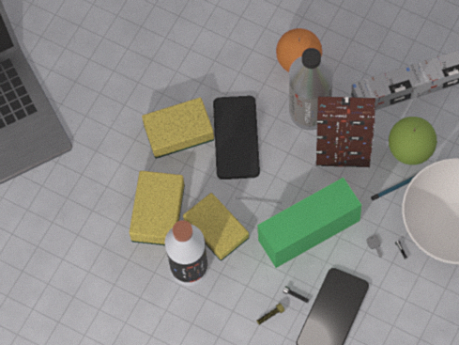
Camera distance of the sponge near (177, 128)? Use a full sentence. Along the camera's viewing axis, the sponge near (177, 128) is 2.54 m out.
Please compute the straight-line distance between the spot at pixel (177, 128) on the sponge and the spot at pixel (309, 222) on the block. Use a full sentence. The Euclidean distance from the spot at pixel (177, 128) on the sponge to the spot at pixel (309, 222) on the block measures 0.28 m.
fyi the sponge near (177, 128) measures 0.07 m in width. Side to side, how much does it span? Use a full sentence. The width of the sponge near (177, 128) is 0.07 m.
